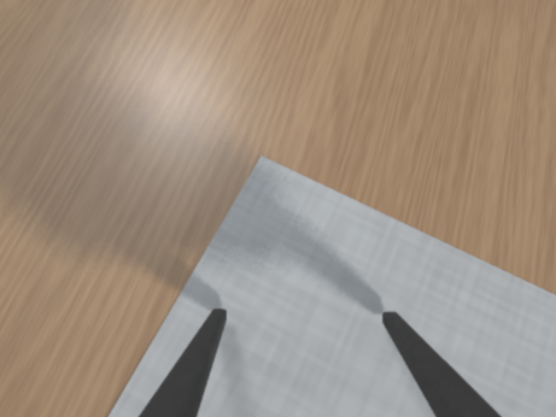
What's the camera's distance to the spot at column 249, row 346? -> 13.5 cm
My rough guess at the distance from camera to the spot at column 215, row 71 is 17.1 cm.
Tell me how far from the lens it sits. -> 17.2 cm
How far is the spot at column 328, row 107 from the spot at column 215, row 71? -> 5.6 cm
